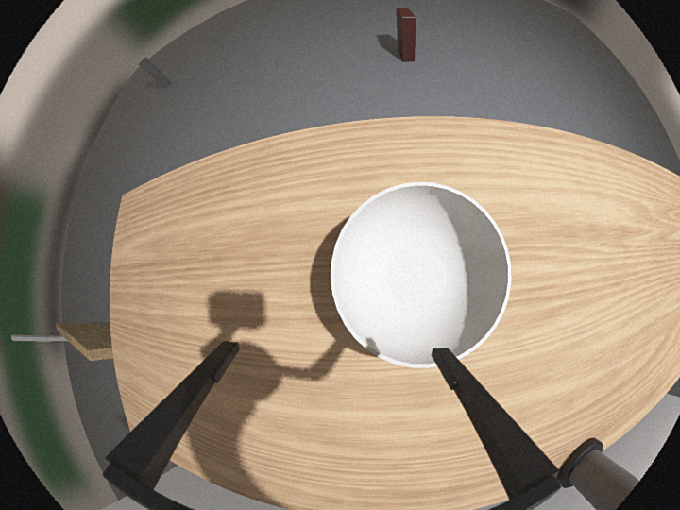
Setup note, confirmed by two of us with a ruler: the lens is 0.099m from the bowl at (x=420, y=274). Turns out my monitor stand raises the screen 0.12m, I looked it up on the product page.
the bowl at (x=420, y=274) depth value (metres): 0.099
